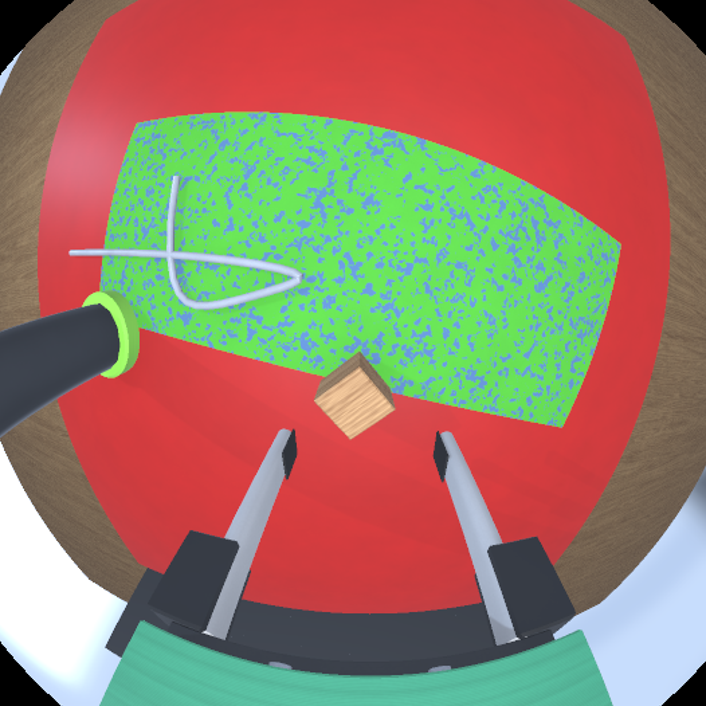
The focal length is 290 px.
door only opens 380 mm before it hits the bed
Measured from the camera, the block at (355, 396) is 194 mm away.
